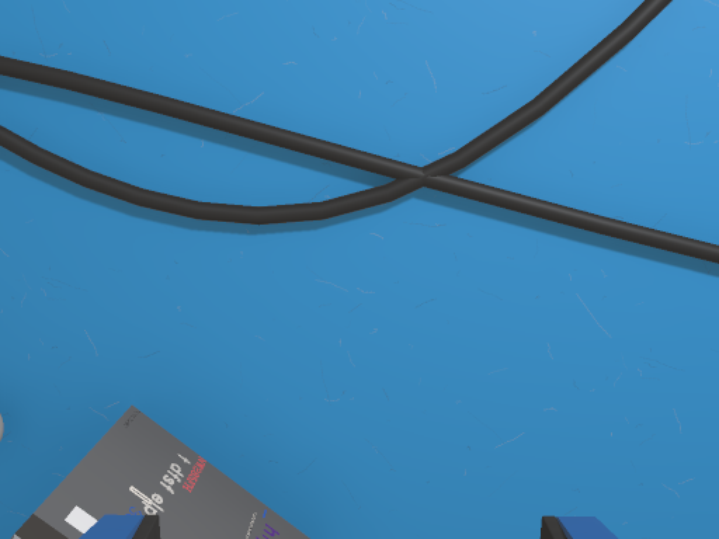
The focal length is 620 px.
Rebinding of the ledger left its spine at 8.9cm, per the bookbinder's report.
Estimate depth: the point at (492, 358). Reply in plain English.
Maybe 22.1cm.
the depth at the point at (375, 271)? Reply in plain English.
Roughly 21.6cm from the viewpoint.
